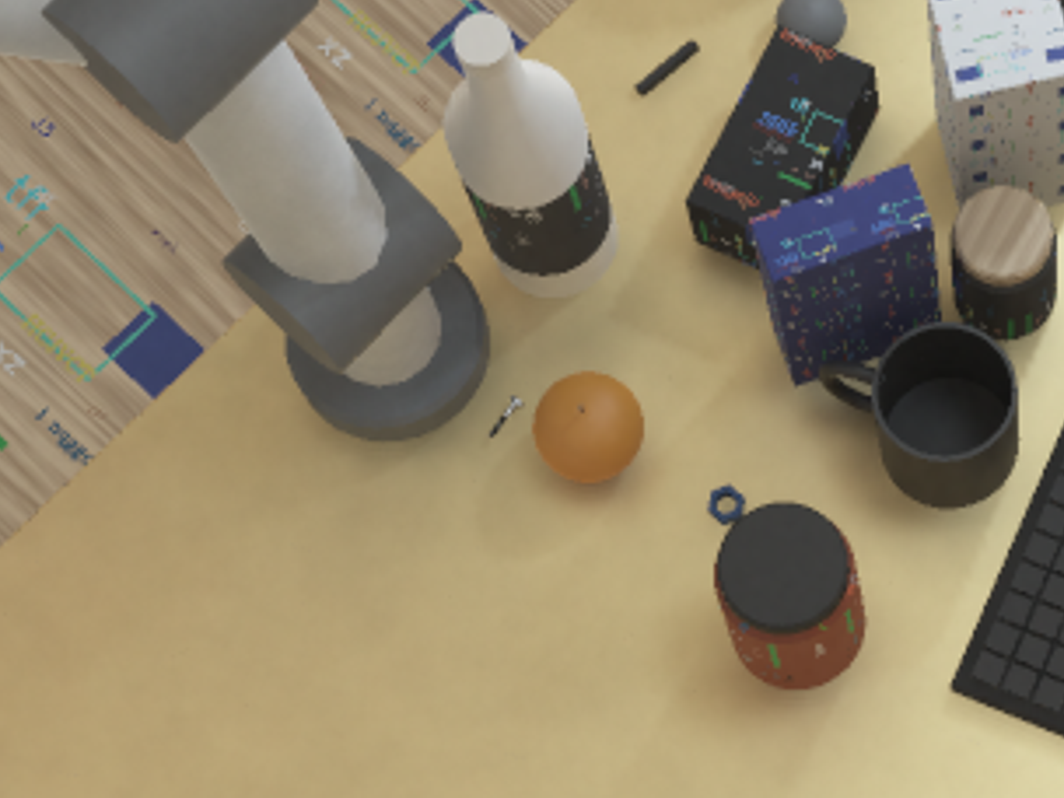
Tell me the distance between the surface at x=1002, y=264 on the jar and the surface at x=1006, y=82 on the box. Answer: Roughly 12 centimeters
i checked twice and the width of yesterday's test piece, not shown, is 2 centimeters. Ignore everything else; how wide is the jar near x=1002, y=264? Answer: Roughly 6 centimeters
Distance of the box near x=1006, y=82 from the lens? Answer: Roughly 203 centimeters
